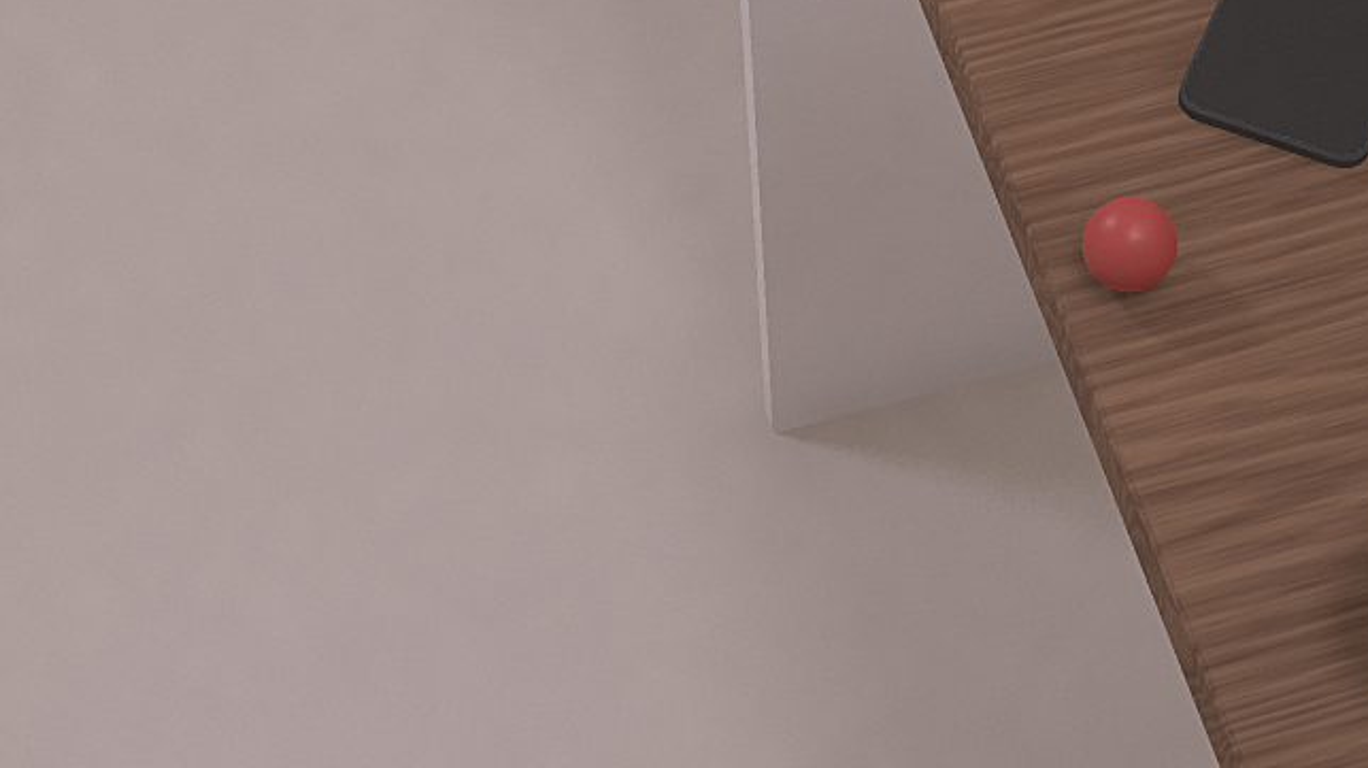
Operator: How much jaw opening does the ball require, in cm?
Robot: 3.4 cm
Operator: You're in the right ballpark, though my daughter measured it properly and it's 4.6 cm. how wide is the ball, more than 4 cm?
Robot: Yes
